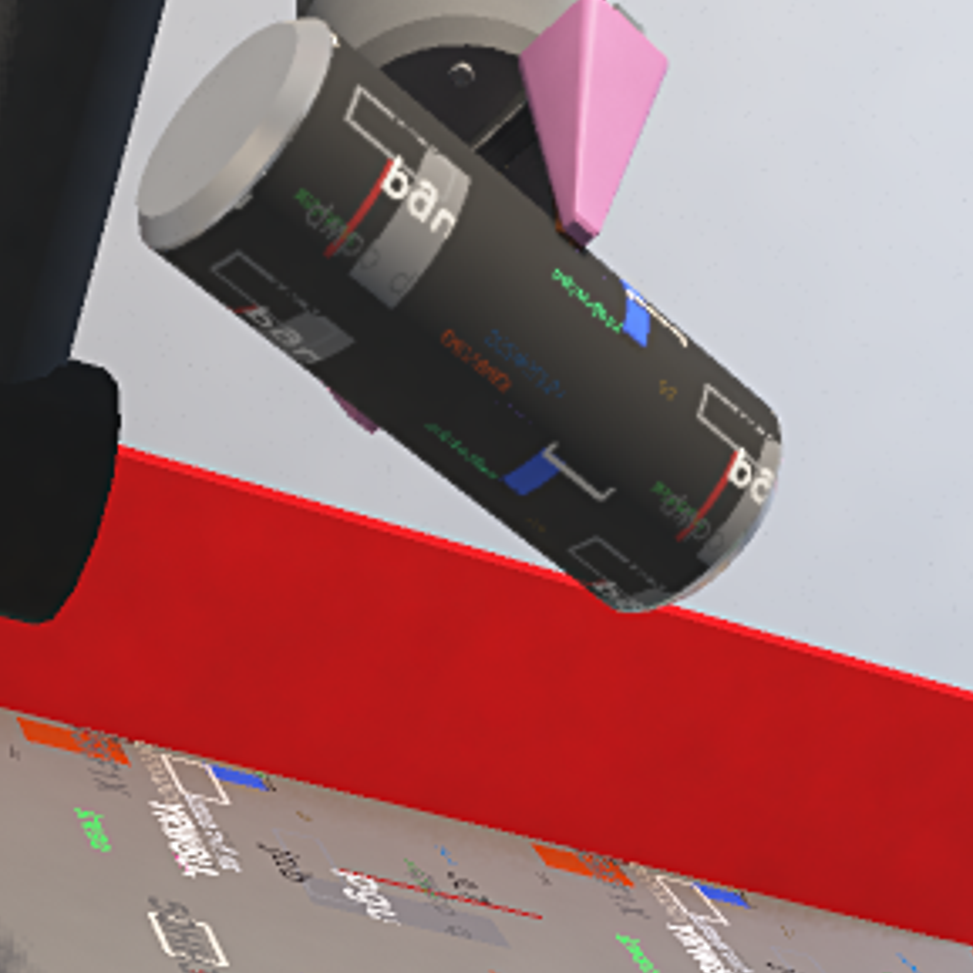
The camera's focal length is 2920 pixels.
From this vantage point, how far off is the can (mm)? 545 millimetres.
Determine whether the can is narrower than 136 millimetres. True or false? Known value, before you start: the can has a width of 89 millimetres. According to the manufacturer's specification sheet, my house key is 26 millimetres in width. True.
